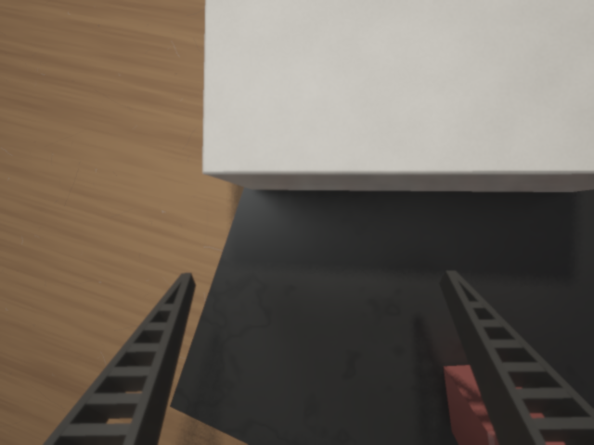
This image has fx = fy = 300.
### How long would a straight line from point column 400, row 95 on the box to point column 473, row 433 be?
Around 13.8 cm

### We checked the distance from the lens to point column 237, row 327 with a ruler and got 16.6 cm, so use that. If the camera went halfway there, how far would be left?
8.3 cm

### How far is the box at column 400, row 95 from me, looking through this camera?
Around 9.5 cm

